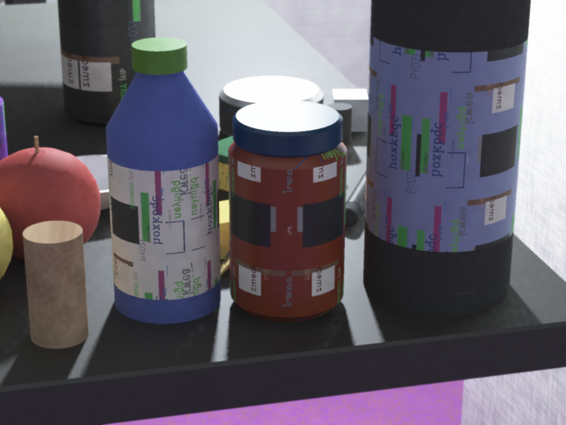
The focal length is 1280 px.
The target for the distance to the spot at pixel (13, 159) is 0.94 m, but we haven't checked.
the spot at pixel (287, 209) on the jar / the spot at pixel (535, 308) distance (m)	0.163
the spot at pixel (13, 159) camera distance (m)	0.783
